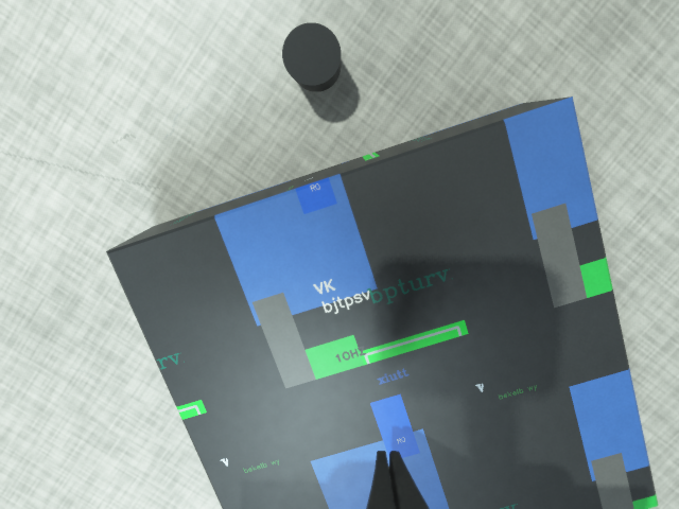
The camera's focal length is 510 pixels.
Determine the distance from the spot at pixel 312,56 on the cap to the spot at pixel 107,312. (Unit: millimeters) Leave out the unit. 119
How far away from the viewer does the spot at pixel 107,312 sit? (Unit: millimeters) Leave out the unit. 189
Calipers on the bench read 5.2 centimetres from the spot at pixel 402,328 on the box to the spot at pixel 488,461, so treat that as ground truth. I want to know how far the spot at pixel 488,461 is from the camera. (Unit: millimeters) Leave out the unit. 157
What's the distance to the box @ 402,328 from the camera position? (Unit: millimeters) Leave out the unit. 147
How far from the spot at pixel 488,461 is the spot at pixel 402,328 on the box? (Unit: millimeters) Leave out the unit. 52
